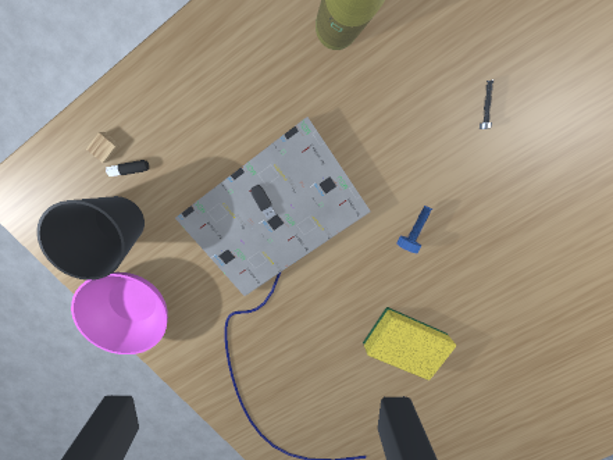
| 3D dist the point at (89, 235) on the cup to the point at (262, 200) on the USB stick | 22 cm |
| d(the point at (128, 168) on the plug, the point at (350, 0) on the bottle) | 29.2 cm |
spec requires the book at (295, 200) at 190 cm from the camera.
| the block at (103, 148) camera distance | 34.4 cm |
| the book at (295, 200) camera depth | 37.4 cm |
